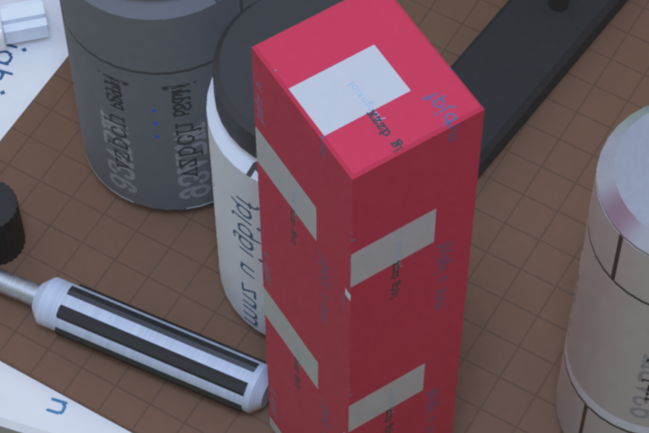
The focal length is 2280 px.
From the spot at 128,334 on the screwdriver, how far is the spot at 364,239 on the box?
From the spot at 128,334 on the screwdriver to the spot at 364,239 on the box it is 0.176 metres.
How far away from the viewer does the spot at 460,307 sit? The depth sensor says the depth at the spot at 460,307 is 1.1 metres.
The spot at 460,307 sits 1.1 metres from the camera.
